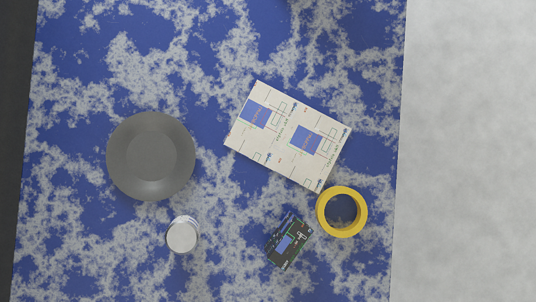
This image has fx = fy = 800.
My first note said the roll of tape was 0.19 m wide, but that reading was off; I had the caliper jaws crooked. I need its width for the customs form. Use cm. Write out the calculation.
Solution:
Distance from the camera ≈ 164.4 cm
Opposite edges: (322, 192), (360, 230)
Span in the image = √((360 − 322)² + (230 − 192)²) = 54 px
Physical span = distance from the camera × span in the image / focal length = 164.4 × 54 / 800 = 11.1 cm
